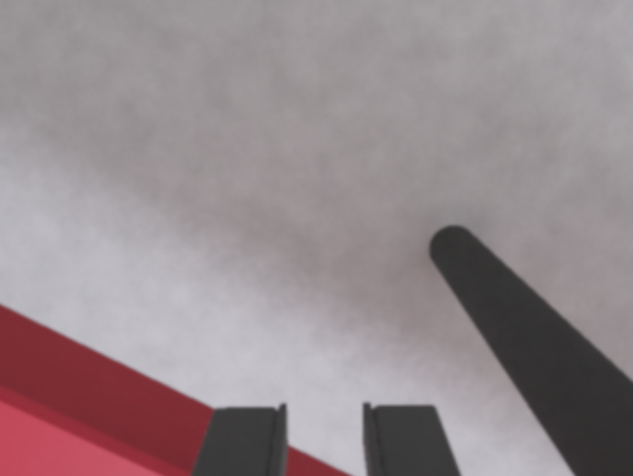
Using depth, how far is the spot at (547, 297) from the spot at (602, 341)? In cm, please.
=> approx. 15cm
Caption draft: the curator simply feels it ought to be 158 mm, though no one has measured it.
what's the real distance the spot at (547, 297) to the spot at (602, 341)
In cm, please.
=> approx. 15cm
